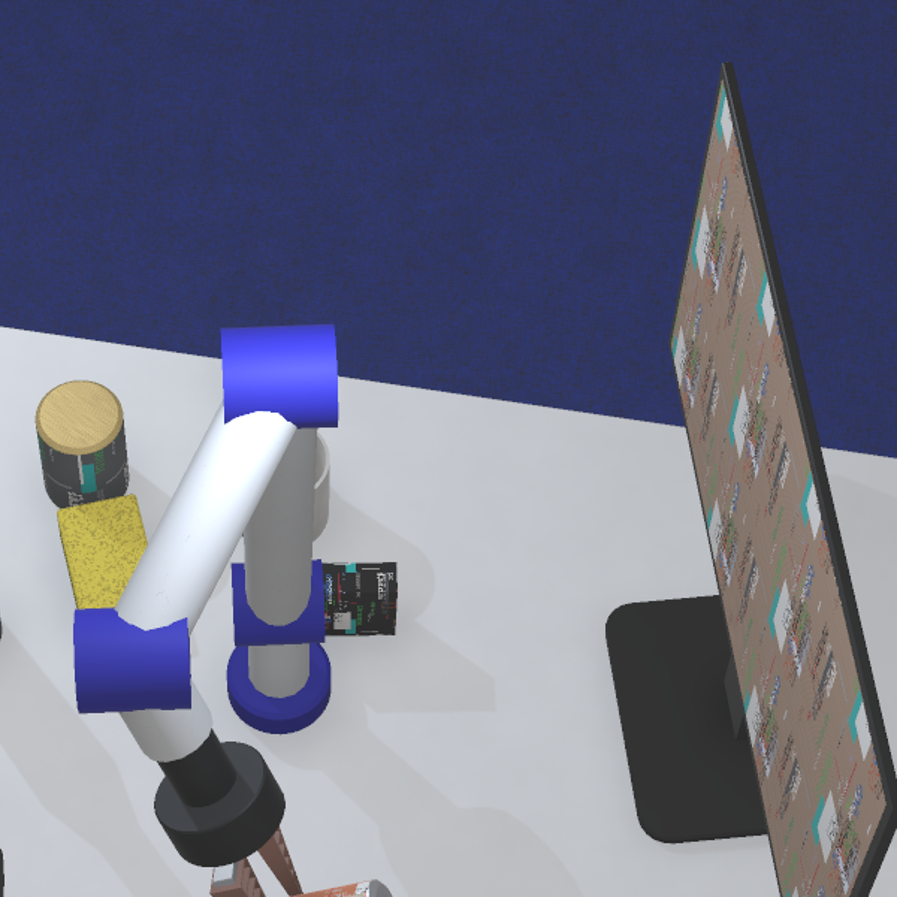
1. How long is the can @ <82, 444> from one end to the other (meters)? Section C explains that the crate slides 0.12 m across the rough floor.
Around 0.11 m.
